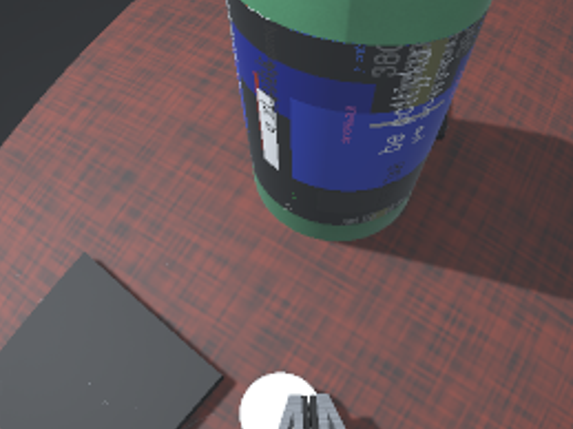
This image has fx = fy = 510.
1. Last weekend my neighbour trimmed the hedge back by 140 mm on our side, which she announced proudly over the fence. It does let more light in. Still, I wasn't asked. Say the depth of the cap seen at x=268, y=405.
The camera is 149 mm from the cap seen at x=268, y=405.
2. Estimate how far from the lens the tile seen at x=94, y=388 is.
Roughly 161 mm.
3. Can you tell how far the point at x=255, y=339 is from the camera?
The point at x=255, y=339 sits about 175 mm away.
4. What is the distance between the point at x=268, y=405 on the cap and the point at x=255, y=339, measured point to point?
31 mm
